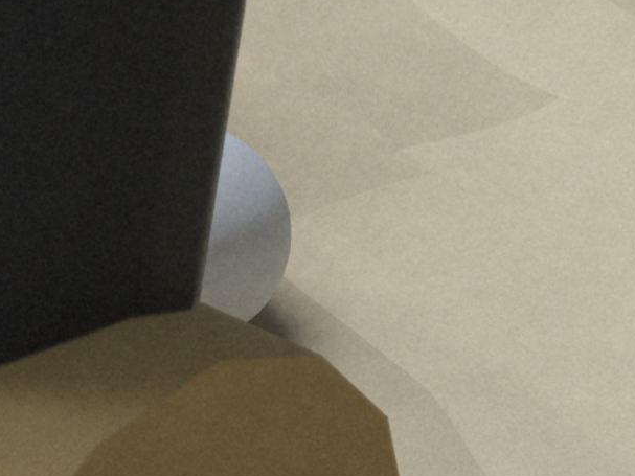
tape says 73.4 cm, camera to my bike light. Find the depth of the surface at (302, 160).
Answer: About 68.2 cm
